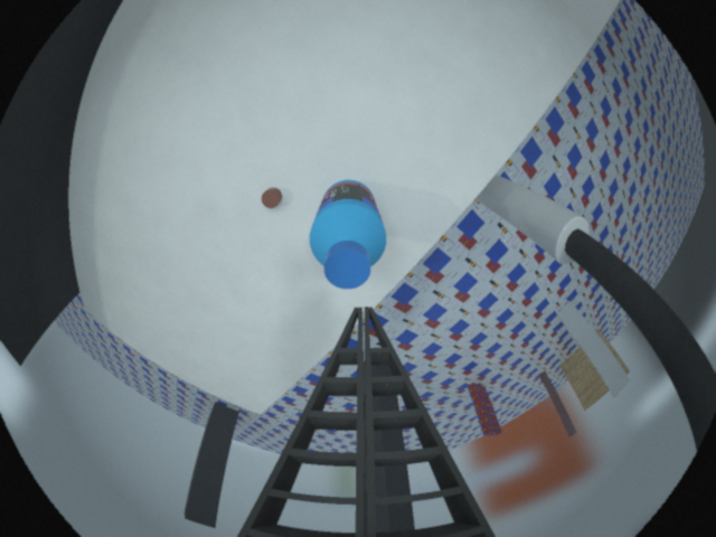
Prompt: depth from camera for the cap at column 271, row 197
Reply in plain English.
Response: I'd say 249mm.

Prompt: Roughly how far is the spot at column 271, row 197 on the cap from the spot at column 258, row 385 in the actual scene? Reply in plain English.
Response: roughly 439mm

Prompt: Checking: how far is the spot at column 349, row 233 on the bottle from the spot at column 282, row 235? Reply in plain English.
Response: About 156mm.

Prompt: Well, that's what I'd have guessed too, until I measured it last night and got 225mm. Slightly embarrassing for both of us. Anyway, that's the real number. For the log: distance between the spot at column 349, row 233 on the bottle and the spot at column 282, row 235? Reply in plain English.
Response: The stated value is 225mm.

